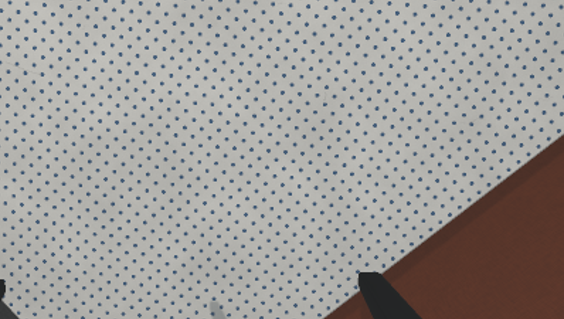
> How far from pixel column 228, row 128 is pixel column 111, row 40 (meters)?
0.106 metres
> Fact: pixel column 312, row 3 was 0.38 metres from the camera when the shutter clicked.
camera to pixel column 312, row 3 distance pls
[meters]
0.38 metres
